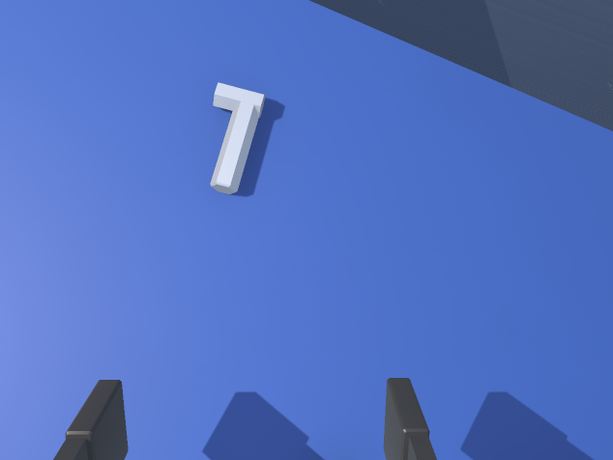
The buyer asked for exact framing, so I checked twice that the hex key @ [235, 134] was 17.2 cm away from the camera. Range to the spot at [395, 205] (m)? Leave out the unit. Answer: 0.179
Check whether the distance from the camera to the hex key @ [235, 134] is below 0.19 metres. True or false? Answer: True
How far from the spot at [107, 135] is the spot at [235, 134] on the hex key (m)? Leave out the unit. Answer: 0.041
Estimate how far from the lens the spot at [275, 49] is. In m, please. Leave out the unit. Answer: 0.19
